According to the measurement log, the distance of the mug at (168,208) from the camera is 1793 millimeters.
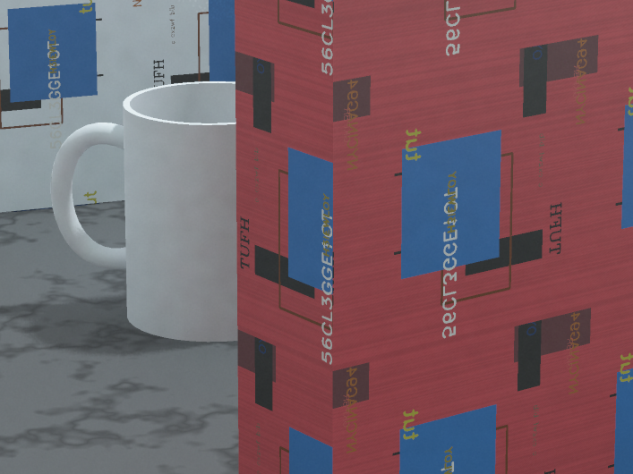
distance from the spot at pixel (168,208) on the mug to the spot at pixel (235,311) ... 75 millimeters
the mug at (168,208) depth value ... 1793 millimeters
